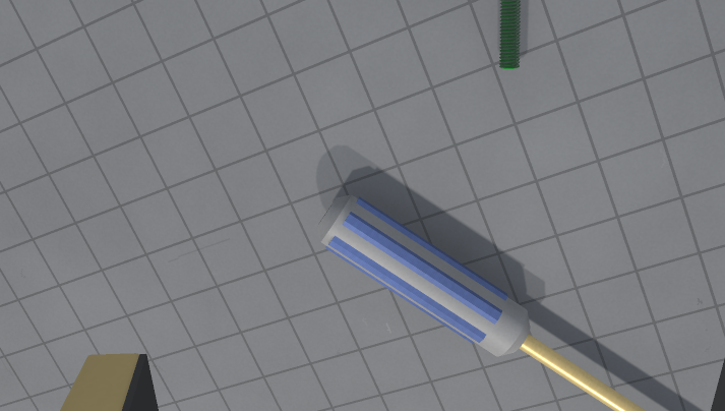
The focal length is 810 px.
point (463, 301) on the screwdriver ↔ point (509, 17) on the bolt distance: 7.2 cm
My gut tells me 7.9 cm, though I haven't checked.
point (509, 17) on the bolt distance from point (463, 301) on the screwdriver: 7.2 cm
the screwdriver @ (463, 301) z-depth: 21.1 cm
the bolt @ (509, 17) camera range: 19.2 cm
